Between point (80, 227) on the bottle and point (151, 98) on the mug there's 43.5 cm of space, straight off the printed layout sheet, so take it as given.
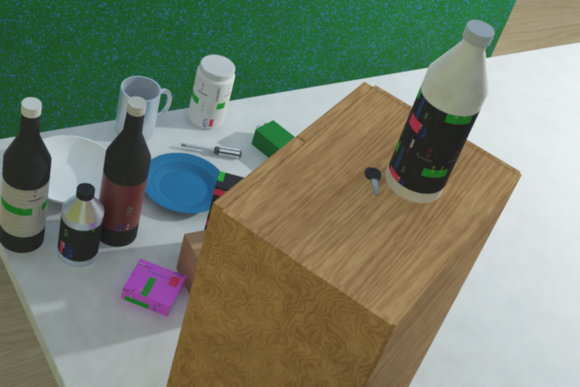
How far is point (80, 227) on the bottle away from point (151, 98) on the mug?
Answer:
43.5 cm
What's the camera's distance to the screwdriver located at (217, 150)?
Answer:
205.9 cm
